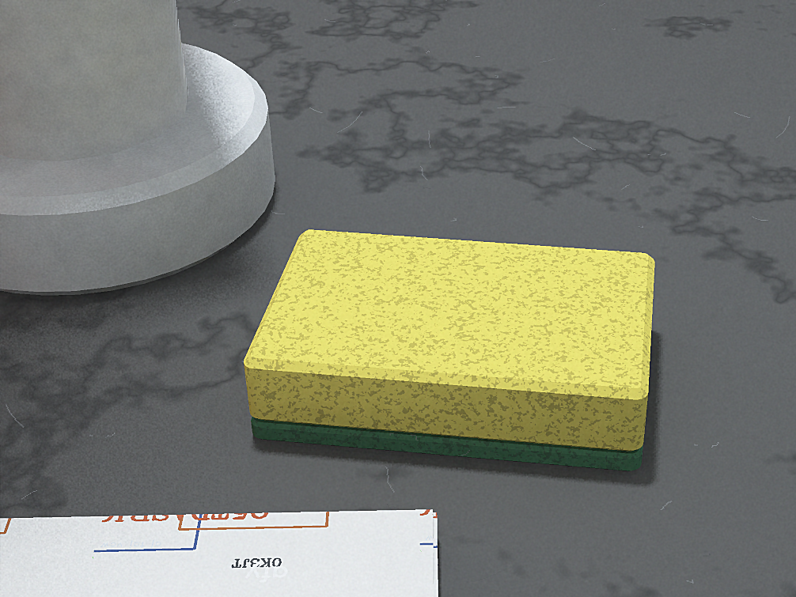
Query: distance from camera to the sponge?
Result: 358 mm
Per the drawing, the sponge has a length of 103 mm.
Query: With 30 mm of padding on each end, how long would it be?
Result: 163 mm
